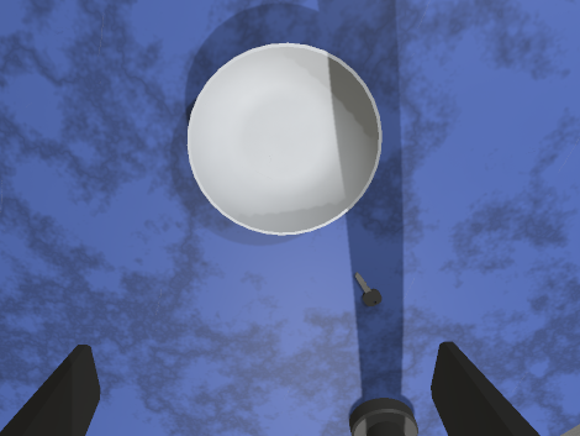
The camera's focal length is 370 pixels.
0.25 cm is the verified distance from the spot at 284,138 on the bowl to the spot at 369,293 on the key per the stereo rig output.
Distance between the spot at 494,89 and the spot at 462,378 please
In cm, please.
36.7 cm

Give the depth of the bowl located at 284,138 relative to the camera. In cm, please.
37.8 cm

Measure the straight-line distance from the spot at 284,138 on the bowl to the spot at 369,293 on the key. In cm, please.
Roughly 21.4 cm. The 0.25 cm figure must have the wrong number or unit.

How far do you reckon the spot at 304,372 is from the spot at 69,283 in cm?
32.2 cm

